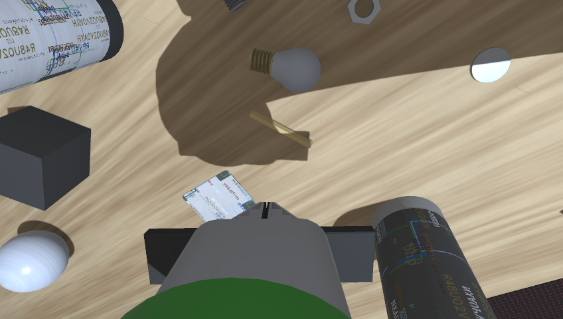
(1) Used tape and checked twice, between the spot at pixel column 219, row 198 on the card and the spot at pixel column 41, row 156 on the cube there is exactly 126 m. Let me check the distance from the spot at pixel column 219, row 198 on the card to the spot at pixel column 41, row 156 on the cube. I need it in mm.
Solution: Roughly 126 millimeters. The 126 m figure must have the wrong number or unit.
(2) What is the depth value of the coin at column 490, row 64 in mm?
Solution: around 177 millimeters
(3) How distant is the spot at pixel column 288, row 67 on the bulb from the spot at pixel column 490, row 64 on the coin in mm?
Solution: around 120 millimeters
